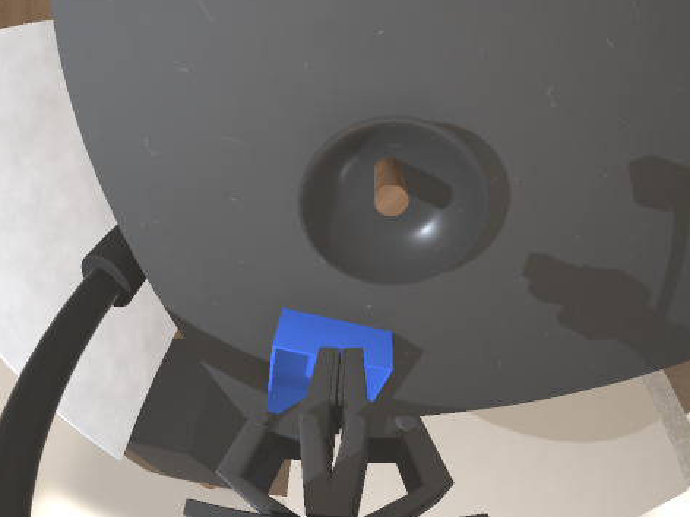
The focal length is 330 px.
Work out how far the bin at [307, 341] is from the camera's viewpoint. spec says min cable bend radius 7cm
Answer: 35cm.
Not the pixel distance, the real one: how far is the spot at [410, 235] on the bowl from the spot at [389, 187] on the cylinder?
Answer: 9.7cm.
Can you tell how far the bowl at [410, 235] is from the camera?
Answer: 30cm.
